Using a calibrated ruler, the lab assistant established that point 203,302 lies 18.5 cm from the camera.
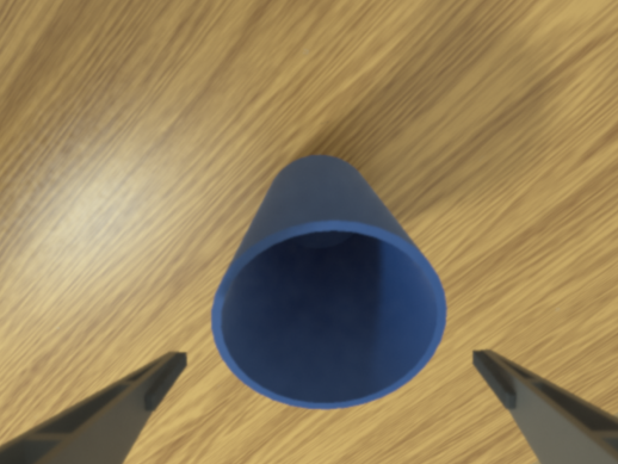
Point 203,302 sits 18.5 cm from the camera.
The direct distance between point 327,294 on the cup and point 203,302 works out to 6.1 cm.
